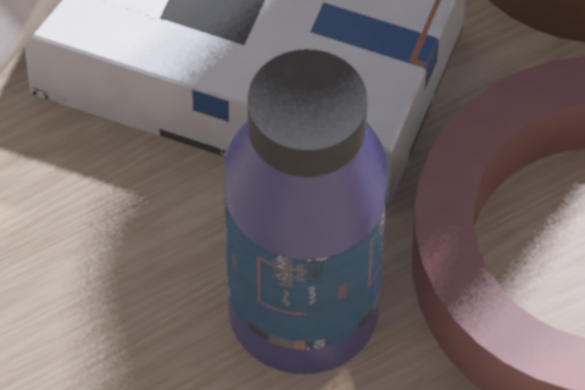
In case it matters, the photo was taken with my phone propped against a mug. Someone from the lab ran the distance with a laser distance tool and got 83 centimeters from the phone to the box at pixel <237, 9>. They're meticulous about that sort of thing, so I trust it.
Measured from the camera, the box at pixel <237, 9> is 83 centimeters away.
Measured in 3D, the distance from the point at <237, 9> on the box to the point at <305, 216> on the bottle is 11 centimeters.
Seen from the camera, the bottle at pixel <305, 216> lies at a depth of 74 centimeters.
